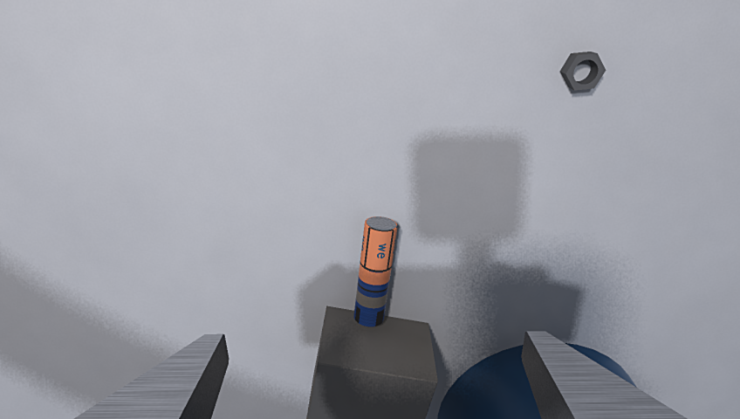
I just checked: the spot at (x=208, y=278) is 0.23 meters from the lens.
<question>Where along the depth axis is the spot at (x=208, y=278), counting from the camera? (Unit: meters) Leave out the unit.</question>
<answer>0.23</answer>
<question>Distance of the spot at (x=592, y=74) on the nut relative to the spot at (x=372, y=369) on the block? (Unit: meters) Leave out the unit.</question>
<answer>0.148</answer>
